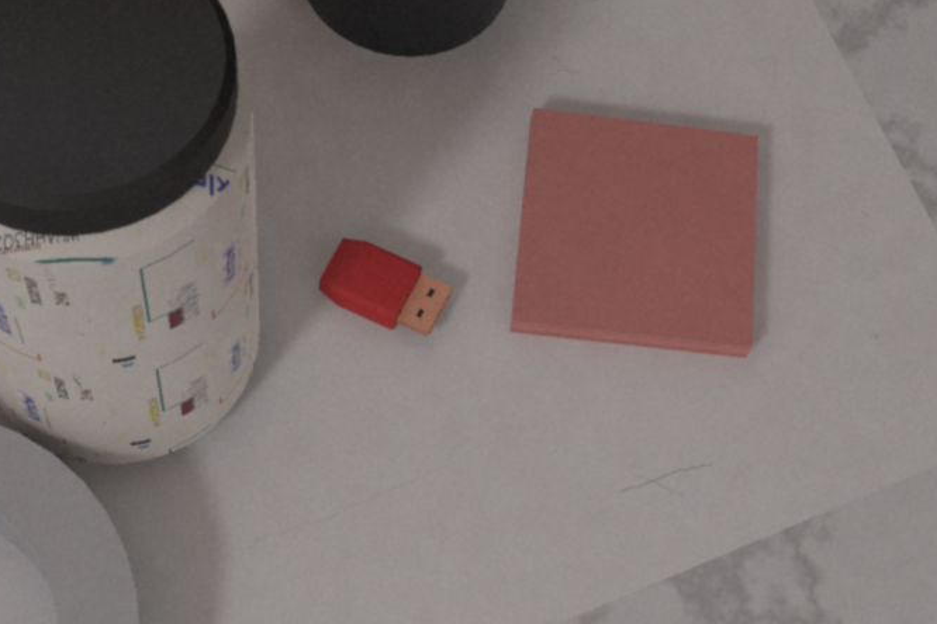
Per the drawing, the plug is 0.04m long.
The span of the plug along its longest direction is 0.04m.
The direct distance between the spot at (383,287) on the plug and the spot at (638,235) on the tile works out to 0.09m.
